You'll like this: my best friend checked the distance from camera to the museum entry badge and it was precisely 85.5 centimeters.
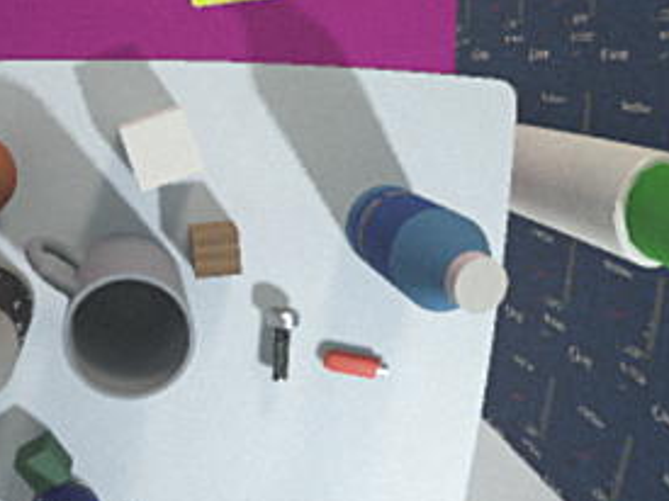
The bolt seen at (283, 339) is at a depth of 51.7 centimeters.
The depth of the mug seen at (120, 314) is 49.6 centimeters.
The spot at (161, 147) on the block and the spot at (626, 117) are 51.8 centimeters apart.
